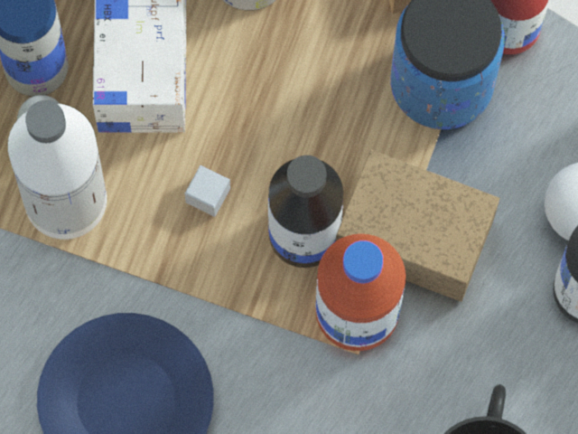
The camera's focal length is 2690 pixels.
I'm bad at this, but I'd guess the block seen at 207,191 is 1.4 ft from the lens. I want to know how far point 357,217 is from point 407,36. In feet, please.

0.5

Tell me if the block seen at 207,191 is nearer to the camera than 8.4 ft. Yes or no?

yes

